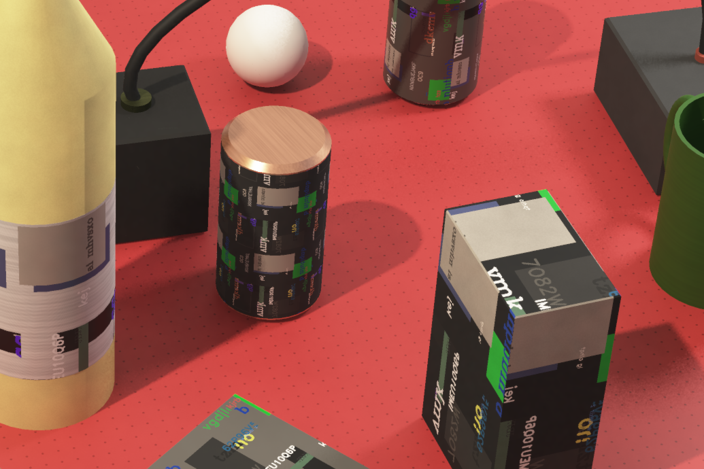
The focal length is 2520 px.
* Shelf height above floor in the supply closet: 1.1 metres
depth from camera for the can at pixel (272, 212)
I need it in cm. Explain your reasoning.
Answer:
Real size ≈ 6.5 cm
Edge pixels: (219, 209), (326, 216)
Size in the image = √((326 - 219)² + (216 - 209)²) = 107 px
Depth = focal length · real size / size in the image = 2520 · 6.5 / 107 = 153.1 cm
